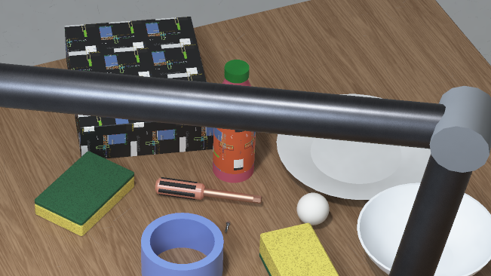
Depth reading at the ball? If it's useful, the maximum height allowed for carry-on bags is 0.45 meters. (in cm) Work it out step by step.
True size ≈ 3.9 cm
Opposite edges: (298, 203), (328, 213)
Apparent size = √((328 − 298)² + (213 − 203)²) = 32 px
Focal length ≈ 1790 px
Distance from the camera = focal length × true size / apparent size = 1790 × 3.9 / 32 = 218.2 cm
